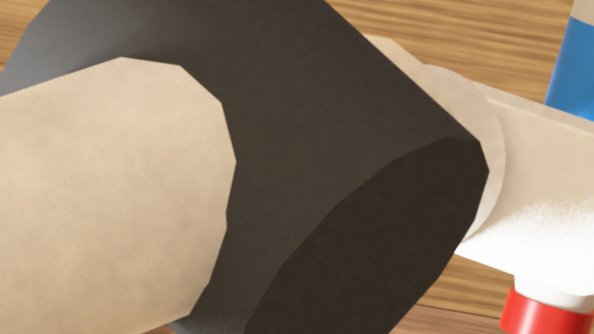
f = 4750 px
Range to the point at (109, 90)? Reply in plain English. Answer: The camera is 1.29 m from the point at (109, 90).
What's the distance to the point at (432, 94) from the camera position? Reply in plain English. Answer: Roughly 1.39 m.
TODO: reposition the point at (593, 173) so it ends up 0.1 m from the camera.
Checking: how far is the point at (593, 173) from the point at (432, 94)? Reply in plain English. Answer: Approximately 0.07 m.
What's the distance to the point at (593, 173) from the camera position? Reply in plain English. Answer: That's 1.43 m.
